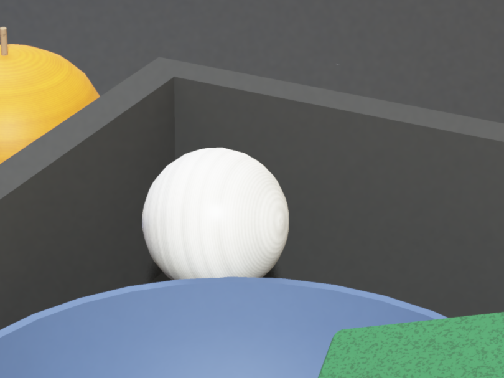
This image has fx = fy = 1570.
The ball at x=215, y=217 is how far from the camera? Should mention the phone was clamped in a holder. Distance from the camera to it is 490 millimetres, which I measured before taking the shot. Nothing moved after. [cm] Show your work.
Distance = 49.0 cm (from the question)
No estimate is needed, so the answer is 49.0 cm.
